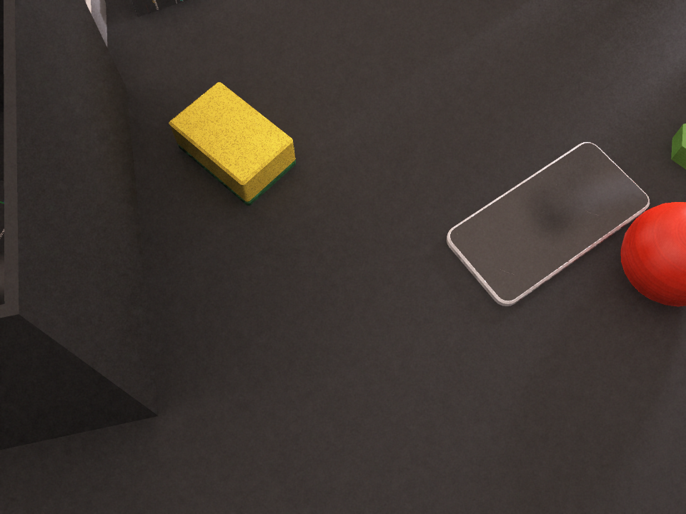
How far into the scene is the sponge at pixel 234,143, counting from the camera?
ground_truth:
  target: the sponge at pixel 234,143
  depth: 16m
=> 16m can't be right. It looks like about 0.526m.
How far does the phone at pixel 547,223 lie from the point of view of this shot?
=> 0.526m
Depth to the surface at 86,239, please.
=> 0.388m
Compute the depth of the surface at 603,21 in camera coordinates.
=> 0.623m
